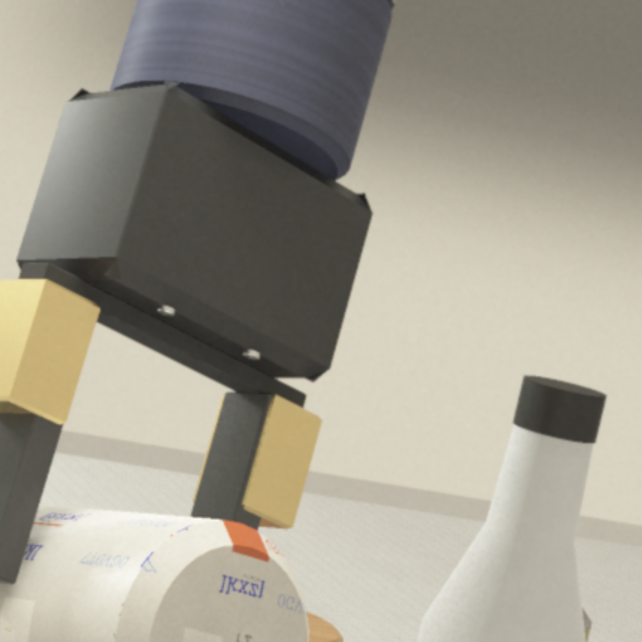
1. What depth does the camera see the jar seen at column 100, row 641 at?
635 mm or so.
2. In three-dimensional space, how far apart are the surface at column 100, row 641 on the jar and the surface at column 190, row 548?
33 mm
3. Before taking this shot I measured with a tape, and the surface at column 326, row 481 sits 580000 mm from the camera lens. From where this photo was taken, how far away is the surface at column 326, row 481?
Roughly 5802 mm. The 580000 mm figure must have the wrong number or unit.
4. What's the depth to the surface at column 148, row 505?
Roughly 1747 mm from the viewpoint.
